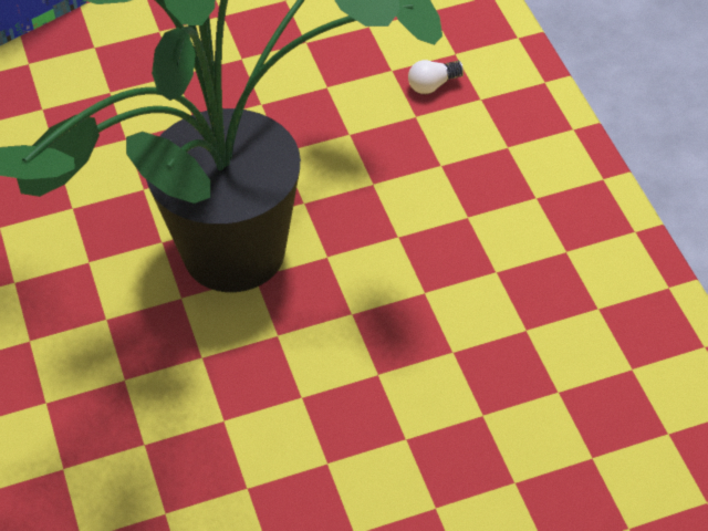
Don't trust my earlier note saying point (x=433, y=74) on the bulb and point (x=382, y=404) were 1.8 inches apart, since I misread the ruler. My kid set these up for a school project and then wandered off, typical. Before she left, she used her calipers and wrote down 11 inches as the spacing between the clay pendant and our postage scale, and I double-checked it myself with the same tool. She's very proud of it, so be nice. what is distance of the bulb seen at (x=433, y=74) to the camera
About 39.7 inches.
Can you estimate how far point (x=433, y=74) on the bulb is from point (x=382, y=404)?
About 9.9 inches.
